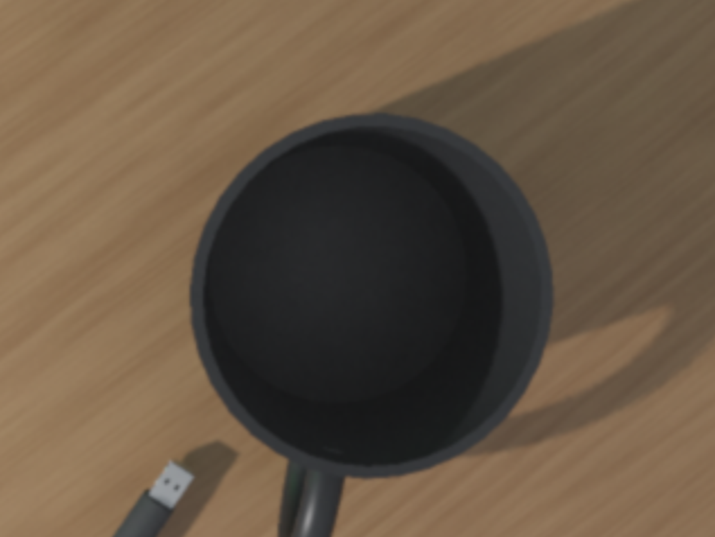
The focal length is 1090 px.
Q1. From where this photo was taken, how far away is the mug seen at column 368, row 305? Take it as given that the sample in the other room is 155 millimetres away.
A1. About 339 millimetres from the camera.

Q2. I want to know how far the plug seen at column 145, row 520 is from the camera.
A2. About 328 millimetres from the camera.

